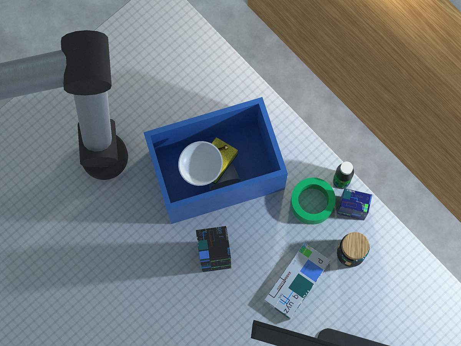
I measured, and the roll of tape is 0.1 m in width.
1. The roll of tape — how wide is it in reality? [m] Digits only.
0.1
